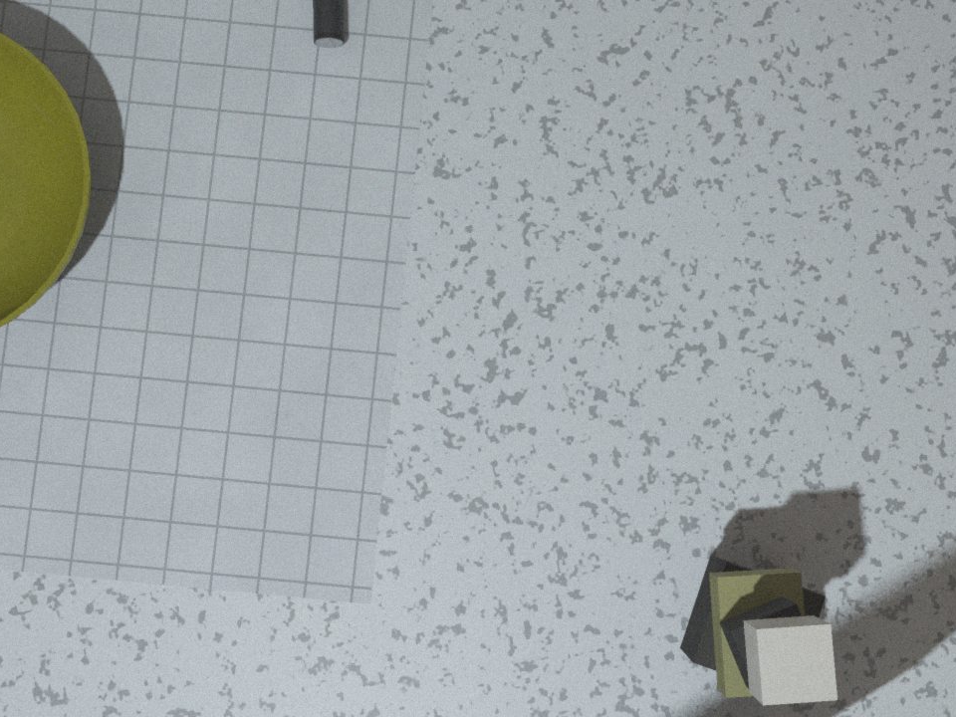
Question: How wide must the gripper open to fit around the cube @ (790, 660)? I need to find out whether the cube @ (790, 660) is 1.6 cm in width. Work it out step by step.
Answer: Depth ≈ 57.0 cm
Endpoints: (747, 663), (833, 657)
Apparent size = √((833 - 747)² + (663 - 657)²) = 86 px
Focal length ≈ 1240 px
Physical size = depth × apparent size / focal length = 57.0 × 86 / 1240 = 4.0 cm
